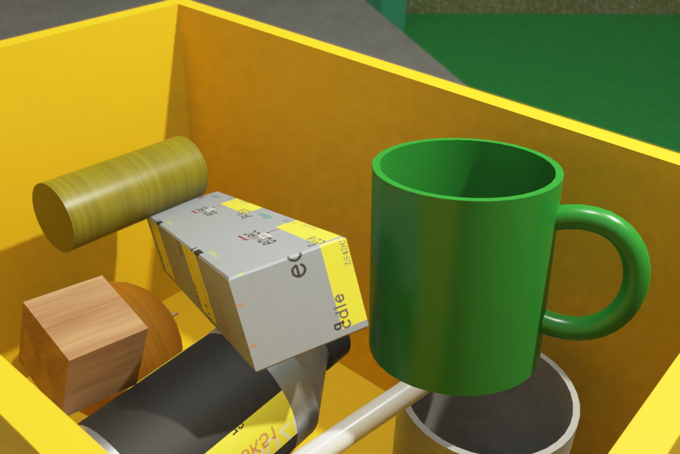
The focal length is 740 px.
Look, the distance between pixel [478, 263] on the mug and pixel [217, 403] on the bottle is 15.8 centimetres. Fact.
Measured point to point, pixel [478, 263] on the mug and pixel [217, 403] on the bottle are 15.8 centimetres apart.
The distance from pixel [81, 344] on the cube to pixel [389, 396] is 18.4 centimetres.
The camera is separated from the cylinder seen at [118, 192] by 54.9 centimetres.
